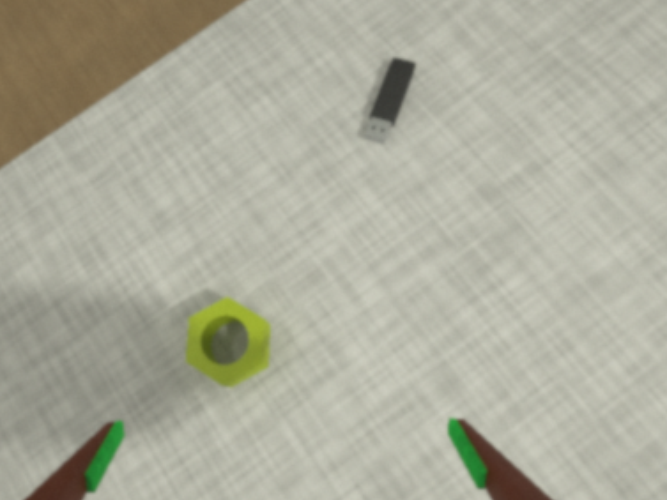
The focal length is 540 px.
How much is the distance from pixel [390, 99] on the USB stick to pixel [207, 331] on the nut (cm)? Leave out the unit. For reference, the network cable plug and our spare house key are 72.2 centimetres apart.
16.1
